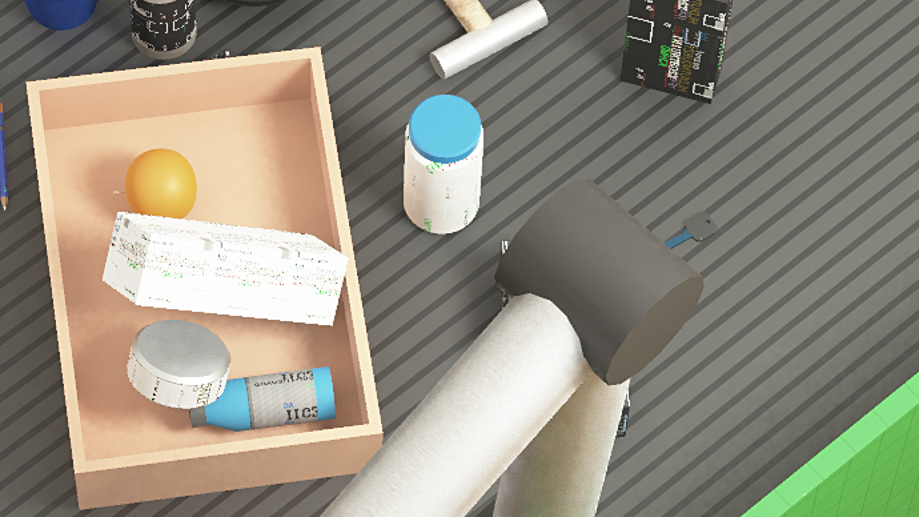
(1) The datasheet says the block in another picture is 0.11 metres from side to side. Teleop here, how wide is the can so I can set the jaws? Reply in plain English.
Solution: I'd estimate 0.08 metres.
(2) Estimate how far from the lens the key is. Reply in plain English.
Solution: Roughly 3.71 metres.
